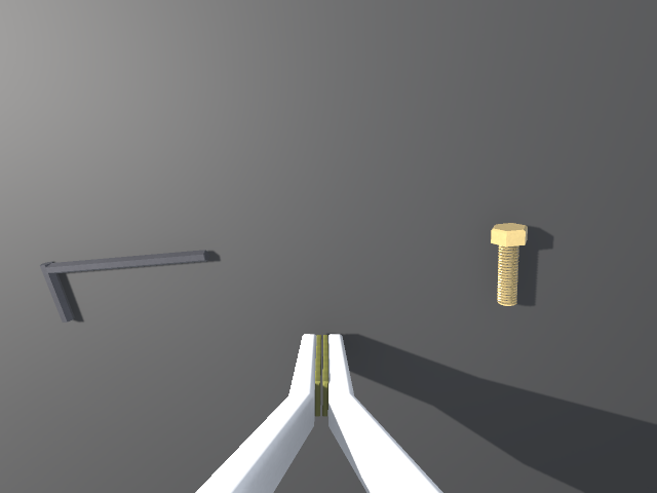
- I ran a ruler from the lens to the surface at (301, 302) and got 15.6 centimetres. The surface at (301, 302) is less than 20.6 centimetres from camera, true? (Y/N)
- Y
